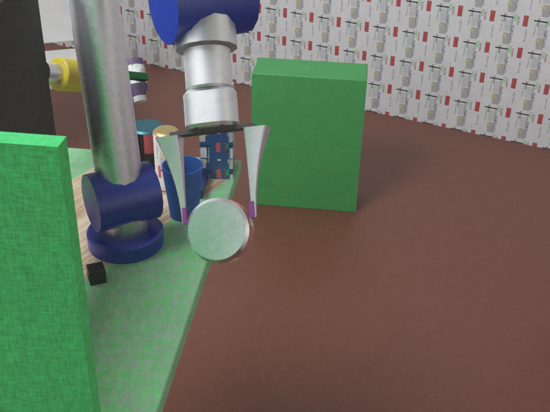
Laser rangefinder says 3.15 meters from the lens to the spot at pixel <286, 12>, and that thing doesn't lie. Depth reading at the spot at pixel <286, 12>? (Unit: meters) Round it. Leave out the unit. 3.15
